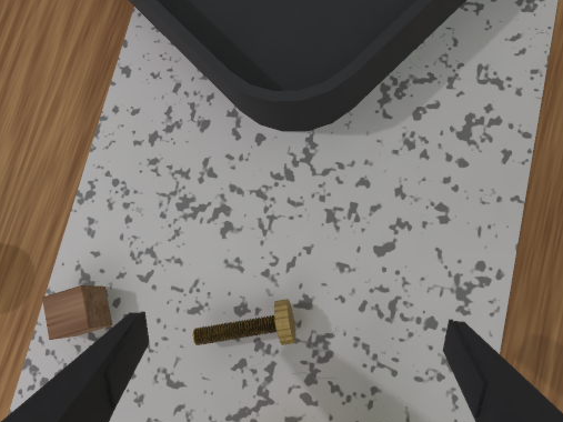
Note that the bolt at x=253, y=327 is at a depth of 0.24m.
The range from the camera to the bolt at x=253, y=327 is 0.24m.
